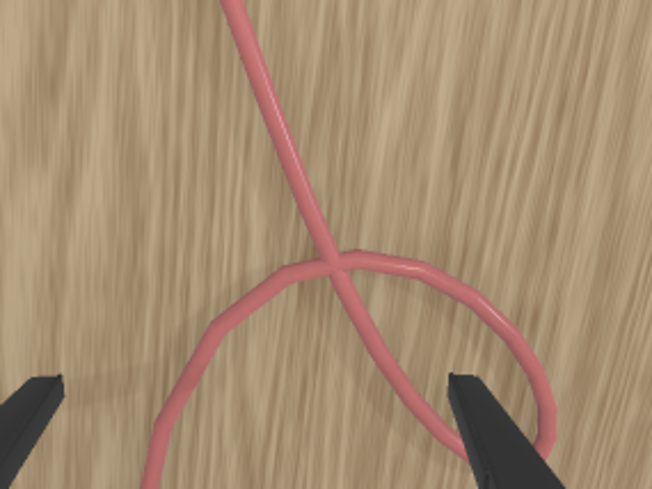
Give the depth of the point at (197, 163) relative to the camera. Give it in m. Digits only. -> 0.142
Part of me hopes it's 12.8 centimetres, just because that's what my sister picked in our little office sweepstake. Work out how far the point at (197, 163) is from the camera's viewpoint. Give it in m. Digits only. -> 0.142
